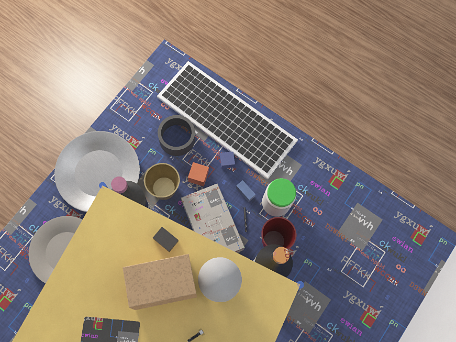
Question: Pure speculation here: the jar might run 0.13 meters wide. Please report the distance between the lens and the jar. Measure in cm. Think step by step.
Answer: True size ≈ 6.7 cm
Opposite edges: (266, 189), (291, 205)
Size in the image = √((291 − 266)² + (205 − 189)²) = 30 px
Focal length ≈ 570 px
Distance = focal length × true size / size in the image = 570 × 6.7 / 30 = 127.3 cm
